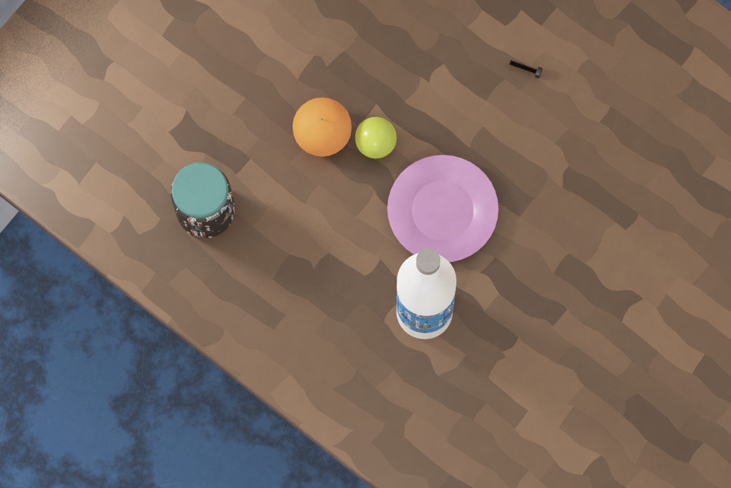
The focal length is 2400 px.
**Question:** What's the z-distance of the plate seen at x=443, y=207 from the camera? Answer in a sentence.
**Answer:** The plate seen at x=443, y=207 has a depth from the camera of 10.7 feet.

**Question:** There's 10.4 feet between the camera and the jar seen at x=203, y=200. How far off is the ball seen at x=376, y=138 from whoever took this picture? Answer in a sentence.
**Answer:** The range from the camera to the ball seen at x=376, y=138 is 10.7 feet.

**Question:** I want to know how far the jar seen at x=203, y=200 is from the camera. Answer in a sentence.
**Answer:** The jar seen at x=203, y=200 is at a depth of 10.4 feet.

